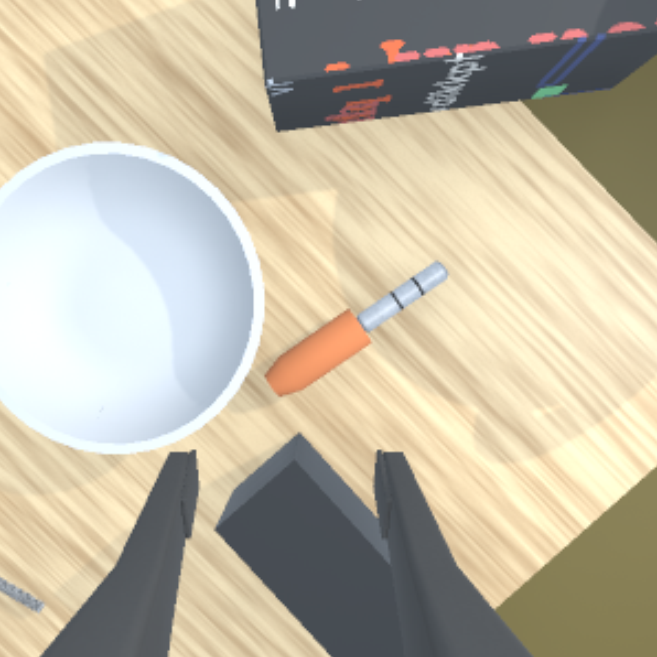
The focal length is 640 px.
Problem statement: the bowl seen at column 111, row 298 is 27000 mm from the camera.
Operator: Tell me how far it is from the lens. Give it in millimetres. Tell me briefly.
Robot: I think there's been a mix-up: it looks like 197 mm, not 27000 mm.
